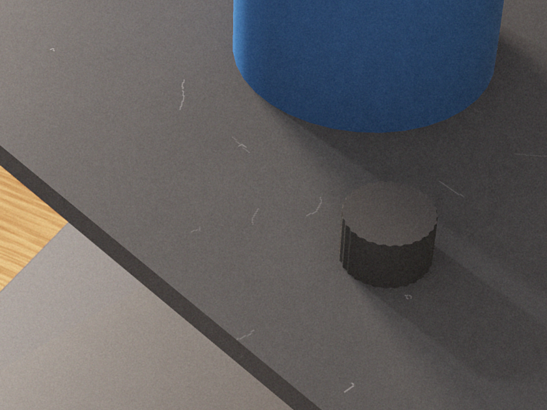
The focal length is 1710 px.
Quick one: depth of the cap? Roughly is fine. It's about 39 cm away.
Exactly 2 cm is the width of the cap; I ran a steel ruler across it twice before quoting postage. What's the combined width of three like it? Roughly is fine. That would be 6 cm.
